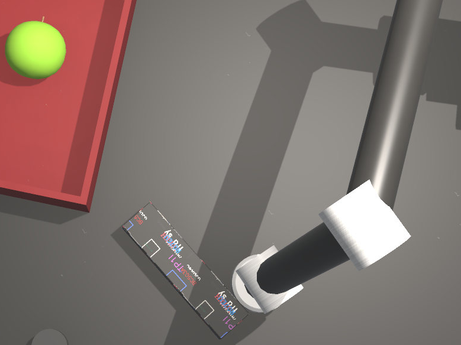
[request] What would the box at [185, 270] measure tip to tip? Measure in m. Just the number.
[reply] 0.183
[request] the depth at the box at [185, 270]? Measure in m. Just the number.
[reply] 1.174
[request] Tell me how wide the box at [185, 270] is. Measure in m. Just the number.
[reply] 0.047
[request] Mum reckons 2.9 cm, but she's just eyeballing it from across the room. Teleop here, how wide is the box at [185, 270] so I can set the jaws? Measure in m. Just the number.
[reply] 0.047
